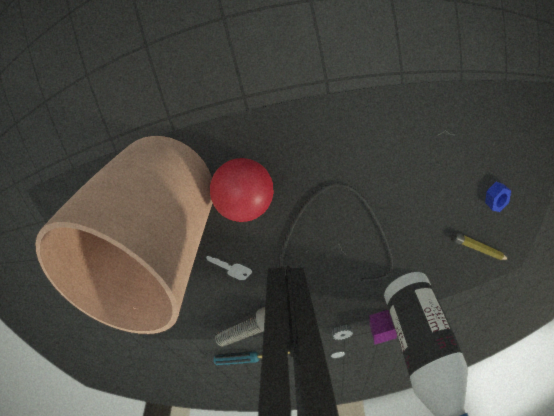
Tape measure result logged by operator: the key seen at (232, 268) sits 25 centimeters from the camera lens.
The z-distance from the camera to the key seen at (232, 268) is 25 centimeters.
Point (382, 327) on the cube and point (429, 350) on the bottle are 10 centimeters apart.
